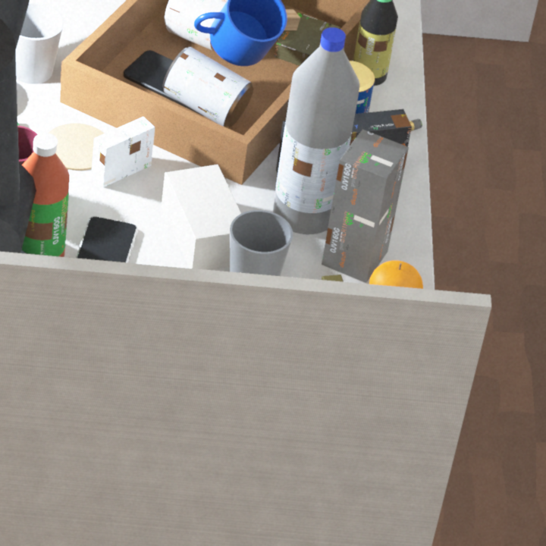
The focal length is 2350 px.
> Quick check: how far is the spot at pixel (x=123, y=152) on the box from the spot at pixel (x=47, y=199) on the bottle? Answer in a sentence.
The vector from the spot at pixel (x=123, y=152) on the box to the spot at pixel (x=47, y=199) on the bottle has a length of 0.22 meters.
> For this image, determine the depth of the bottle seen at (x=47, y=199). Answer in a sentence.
The z-distance from the camera to the bottle seen at (x=47, y=199) is 3.02 meters.
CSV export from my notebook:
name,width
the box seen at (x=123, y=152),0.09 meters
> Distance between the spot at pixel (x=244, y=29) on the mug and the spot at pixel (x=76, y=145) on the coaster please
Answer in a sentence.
The direct distance between the spot at pixel (x=244, y=29) on the mug and the spot at pixel (x=76, y=145) on the coaster works out to 0.3 meters.
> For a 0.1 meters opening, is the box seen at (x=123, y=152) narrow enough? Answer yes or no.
yes
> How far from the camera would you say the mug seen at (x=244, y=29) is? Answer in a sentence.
The mug seen at (x=244, y=29) has a depth from the camera of 3.27 meters.
